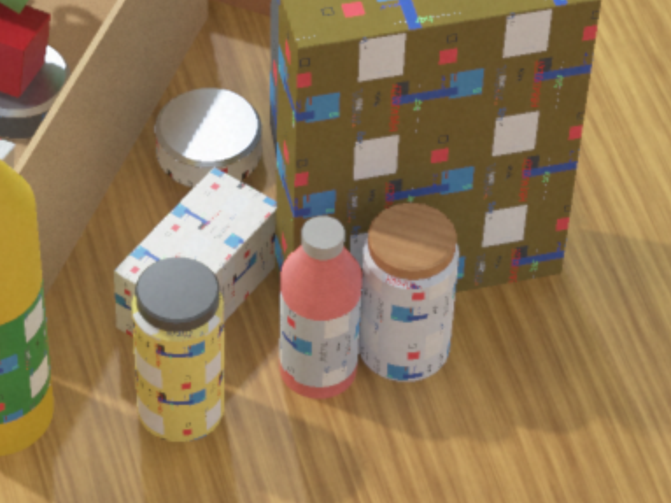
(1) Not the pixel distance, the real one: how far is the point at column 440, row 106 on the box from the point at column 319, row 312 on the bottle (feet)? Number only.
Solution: 0.6
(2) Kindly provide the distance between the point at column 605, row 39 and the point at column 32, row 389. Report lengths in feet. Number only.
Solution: 2
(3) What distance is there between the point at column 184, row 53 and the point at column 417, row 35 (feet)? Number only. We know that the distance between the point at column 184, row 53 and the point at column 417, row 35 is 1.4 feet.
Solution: 1.4
